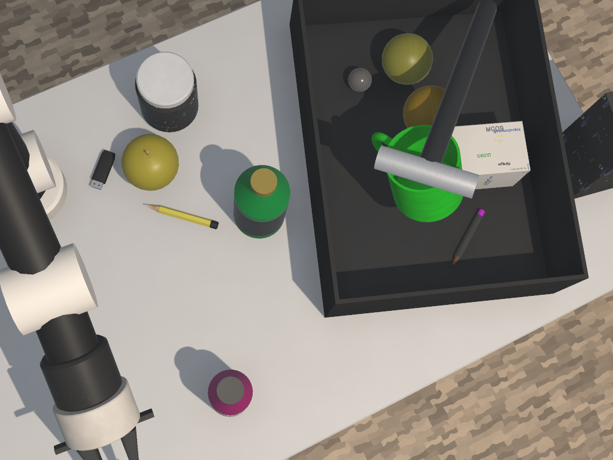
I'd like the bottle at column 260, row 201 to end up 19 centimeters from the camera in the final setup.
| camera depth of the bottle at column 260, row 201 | 105 centimeters |
